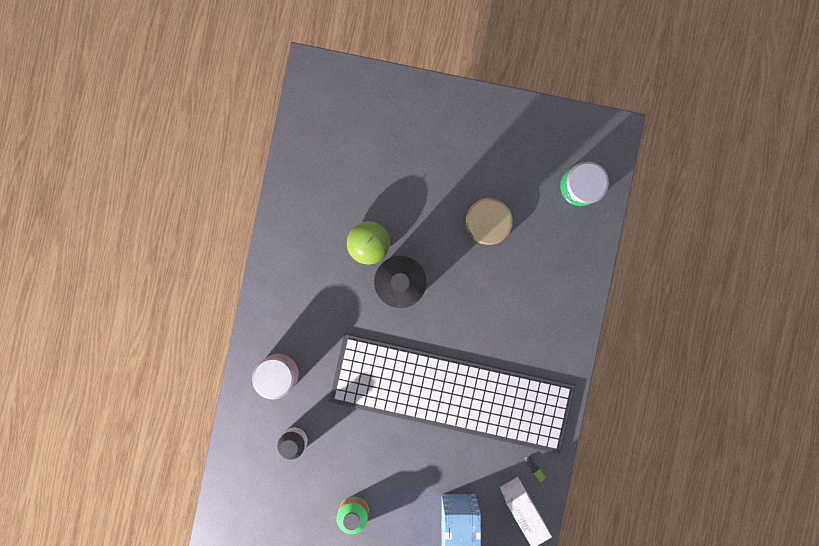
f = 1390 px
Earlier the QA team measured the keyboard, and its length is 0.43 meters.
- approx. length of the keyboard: 0.43 meters
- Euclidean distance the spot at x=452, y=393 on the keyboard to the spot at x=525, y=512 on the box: 0.28 meters
